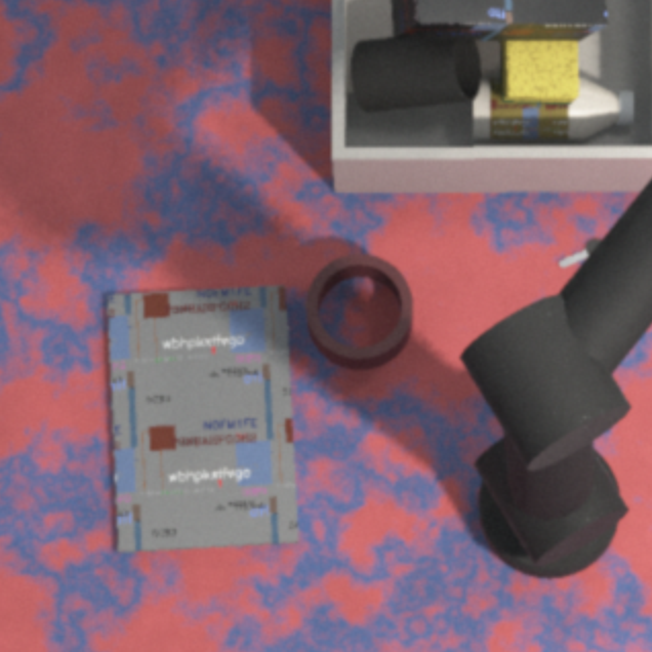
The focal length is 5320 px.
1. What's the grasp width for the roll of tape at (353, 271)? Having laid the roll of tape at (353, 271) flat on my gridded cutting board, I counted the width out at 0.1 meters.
That's given as 0.1 meters.
